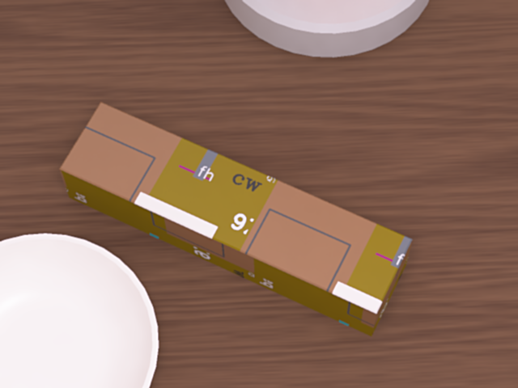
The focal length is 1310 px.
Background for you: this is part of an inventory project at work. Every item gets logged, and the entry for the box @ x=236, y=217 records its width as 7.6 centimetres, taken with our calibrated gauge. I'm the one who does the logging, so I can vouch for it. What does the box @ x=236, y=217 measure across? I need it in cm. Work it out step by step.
Real size = 7.6 cm (from the question)
There's nothing to calculate: the width is 7.6 cm.
